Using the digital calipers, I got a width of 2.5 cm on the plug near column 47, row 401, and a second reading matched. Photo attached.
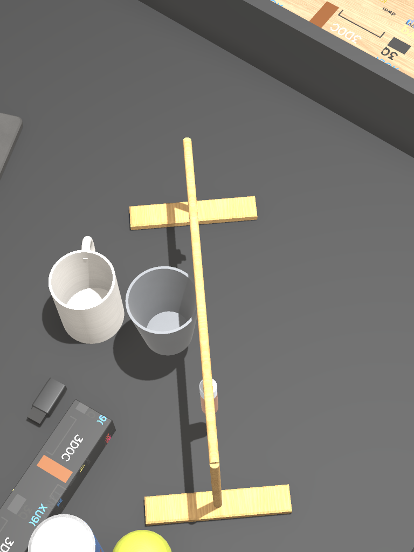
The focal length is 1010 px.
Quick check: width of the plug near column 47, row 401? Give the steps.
Actual size = 2.5 cm, as given
No estimate is needed, so the answer is 2.5 cm.
